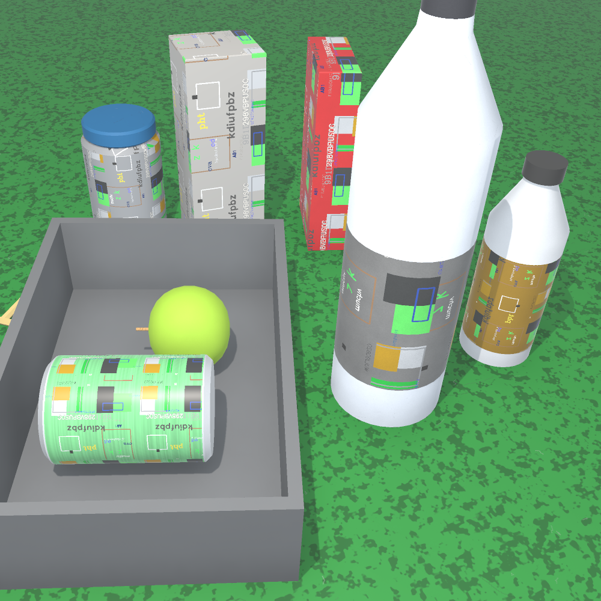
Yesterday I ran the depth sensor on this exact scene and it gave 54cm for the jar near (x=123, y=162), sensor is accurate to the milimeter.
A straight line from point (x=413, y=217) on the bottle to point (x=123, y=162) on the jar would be 26.8cm long.
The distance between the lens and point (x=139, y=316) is 53.4cm.
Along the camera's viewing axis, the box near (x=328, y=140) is 55.1cm out.
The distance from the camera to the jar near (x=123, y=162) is 54cm.
